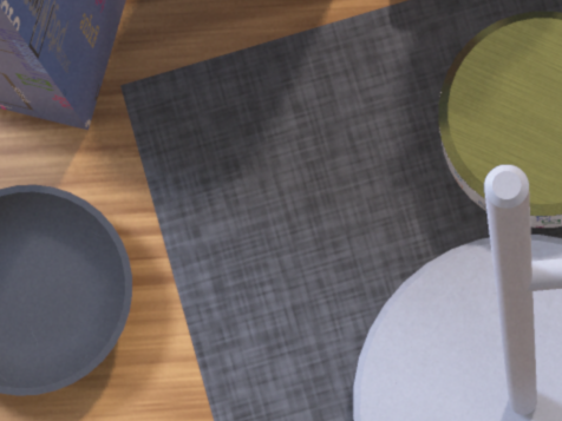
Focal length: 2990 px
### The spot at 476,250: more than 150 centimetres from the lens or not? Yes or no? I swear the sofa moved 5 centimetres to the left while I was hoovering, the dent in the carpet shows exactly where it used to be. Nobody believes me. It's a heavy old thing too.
no

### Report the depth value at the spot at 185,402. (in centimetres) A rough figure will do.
123 centimetres

